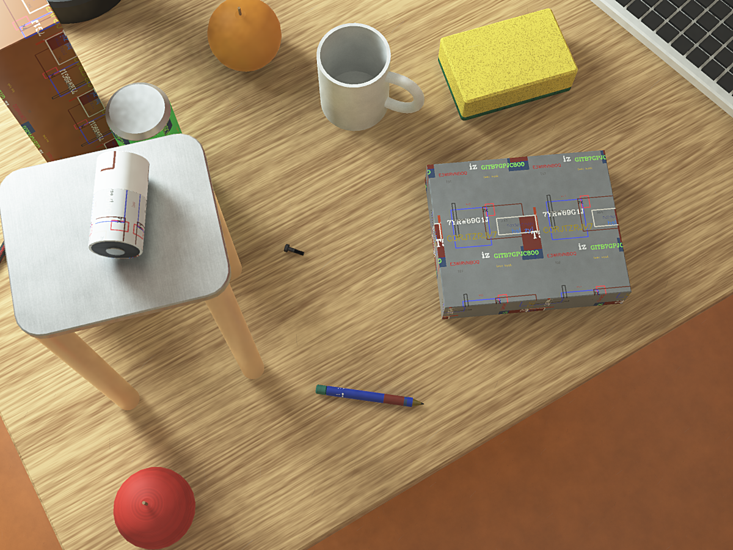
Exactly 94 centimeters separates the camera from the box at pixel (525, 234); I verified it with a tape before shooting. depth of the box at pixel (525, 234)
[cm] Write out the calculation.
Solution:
Depth: about 94.0 cm (as stated)
So the depth is 94.0 cm.
